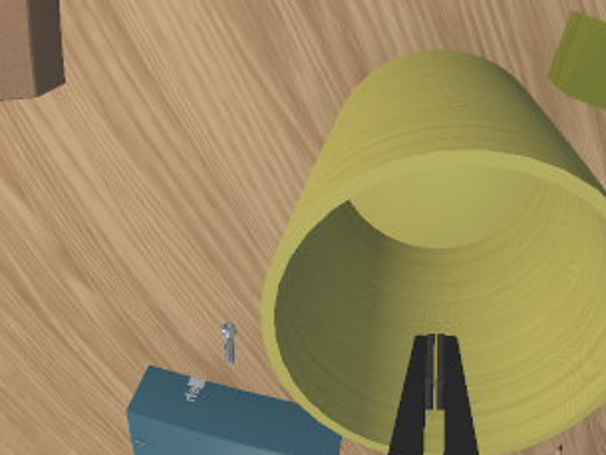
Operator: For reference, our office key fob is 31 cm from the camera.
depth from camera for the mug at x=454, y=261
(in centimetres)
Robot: 20.4cm
